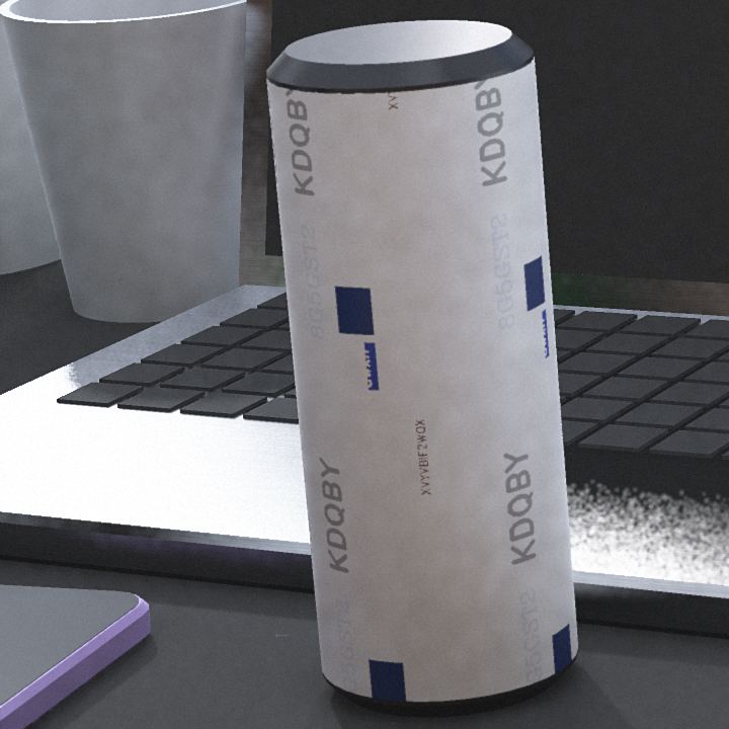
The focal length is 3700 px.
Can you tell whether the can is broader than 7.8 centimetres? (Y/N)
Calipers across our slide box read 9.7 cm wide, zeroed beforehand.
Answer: N
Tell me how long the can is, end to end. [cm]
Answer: ~14 centimetres
